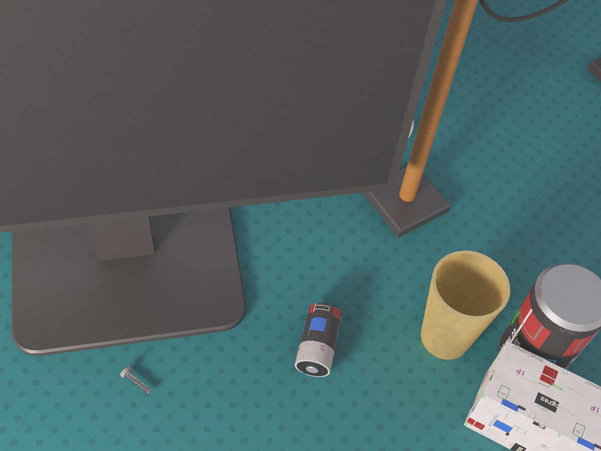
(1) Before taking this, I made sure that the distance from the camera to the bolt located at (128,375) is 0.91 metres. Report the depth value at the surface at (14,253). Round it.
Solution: Depth: 0.98 metres.
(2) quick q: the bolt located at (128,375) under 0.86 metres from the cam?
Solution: no
